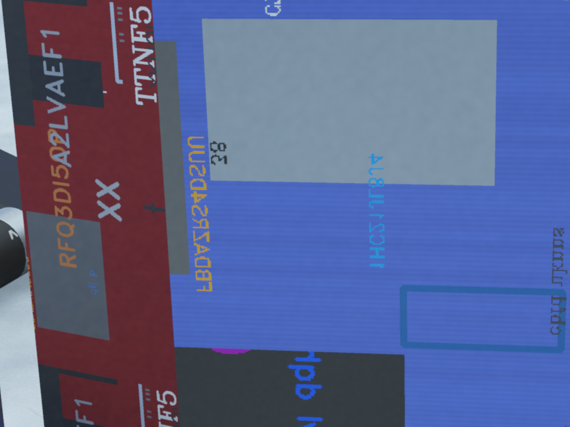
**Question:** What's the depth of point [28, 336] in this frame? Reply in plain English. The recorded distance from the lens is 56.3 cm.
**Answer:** From what you told me, 56.3 cm.

